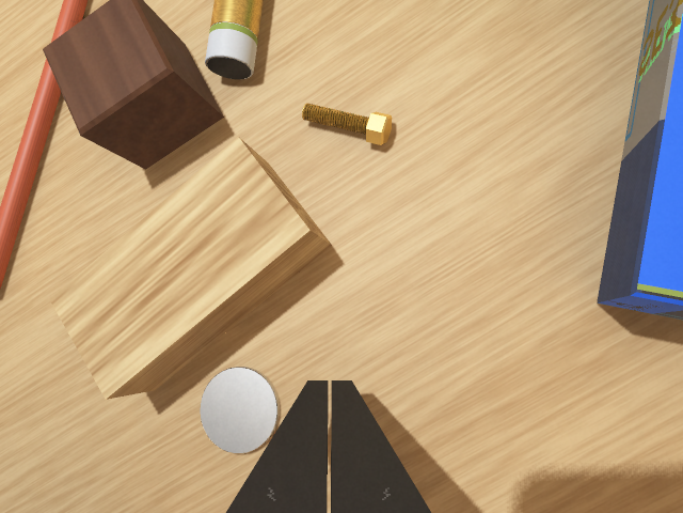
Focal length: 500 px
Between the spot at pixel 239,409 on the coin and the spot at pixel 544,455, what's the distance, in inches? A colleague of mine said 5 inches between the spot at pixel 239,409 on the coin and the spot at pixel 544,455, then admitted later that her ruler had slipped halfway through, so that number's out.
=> About 3.1 inches
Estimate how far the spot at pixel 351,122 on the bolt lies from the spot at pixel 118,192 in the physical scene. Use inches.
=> About 3.1 inches
